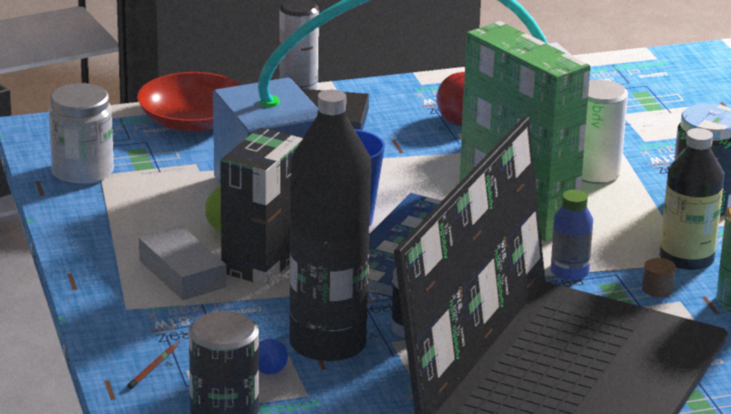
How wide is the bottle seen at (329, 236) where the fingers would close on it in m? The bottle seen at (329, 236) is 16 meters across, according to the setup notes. About 0.09 meters, going by the photo. Is 16 meters a typo?
